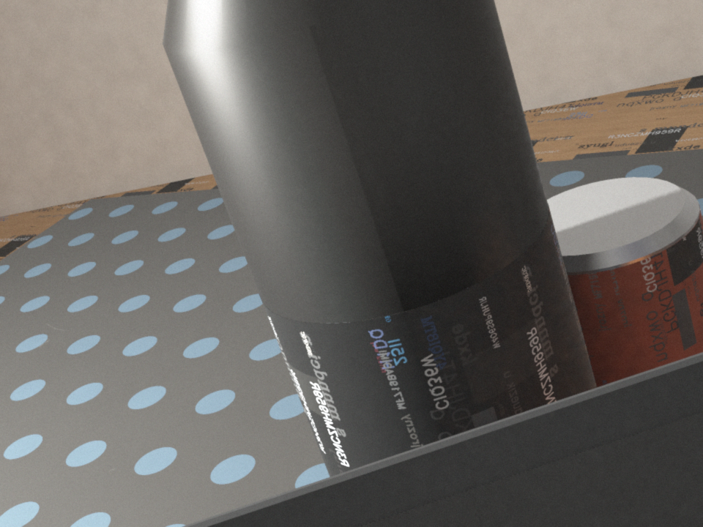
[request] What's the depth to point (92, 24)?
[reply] Roughly 328.9 centimeters.
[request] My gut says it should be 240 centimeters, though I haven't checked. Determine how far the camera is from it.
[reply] Maybe 328.9 centimeters.
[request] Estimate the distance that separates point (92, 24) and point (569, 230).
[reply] I get 309.1 centimeters.
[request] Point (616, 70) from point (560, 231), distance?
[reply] Roughly 265.1 centimeters in a straight line.
